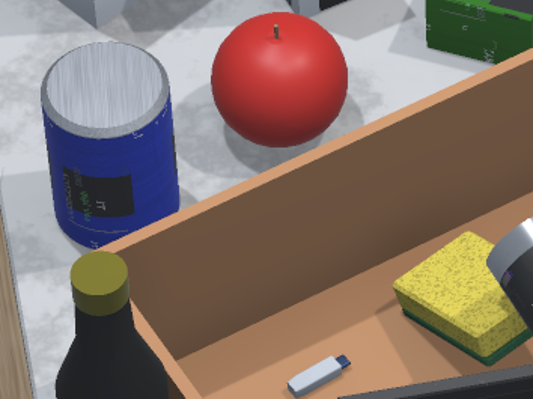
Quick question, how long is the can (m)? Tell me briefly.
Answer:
0.12 meters, roughly.
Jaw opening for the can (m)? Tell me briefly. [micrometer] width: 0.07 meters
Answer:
0.07 meters
